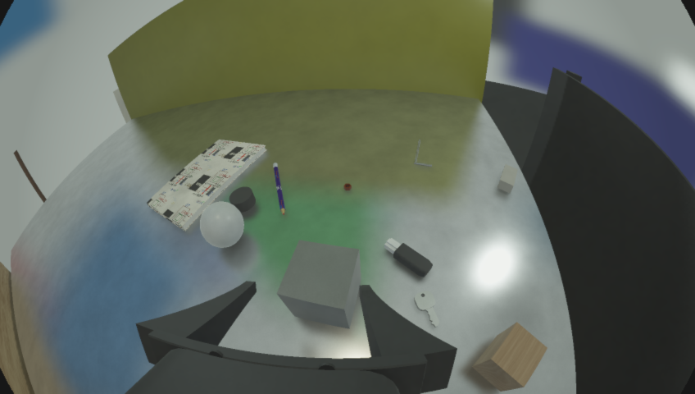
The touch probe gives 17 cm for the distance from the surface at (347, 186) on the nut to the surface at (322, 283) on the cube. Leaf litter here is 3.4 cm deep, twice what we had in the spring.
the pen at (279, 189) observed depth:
31.3 cm
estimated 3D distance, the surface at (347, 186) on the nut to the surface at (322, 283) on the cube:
17 cm
